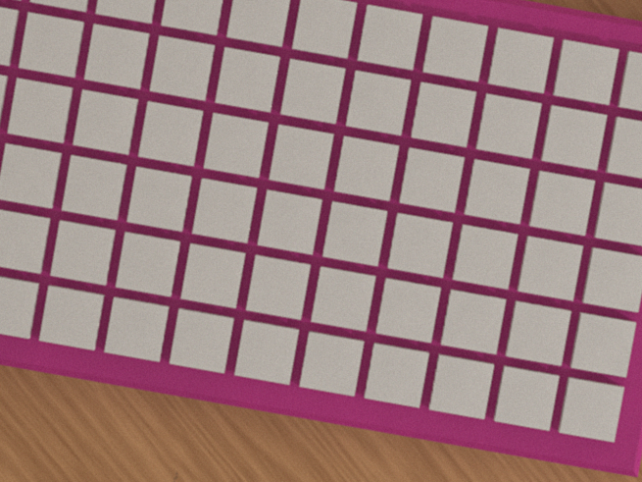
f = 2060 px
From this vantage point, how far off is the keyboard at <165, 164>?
approximately 59 cm
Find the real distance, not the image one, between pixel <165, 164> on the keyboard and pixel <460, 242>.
approximately 9 cm
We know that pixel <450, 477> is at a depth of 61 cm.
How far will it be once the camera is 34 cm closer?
27 cm
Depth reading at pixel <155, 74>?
approximately 59 cm
